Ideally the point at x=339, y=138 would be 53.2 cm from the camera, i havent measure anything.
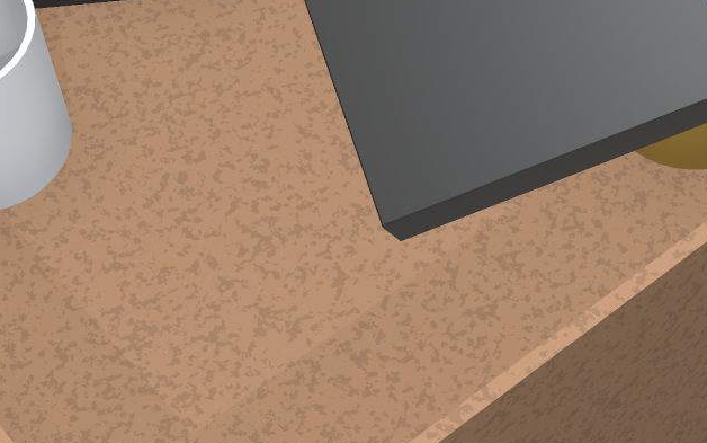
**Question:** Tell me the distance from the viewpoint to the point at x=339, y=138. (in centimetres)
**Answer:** 86 cm

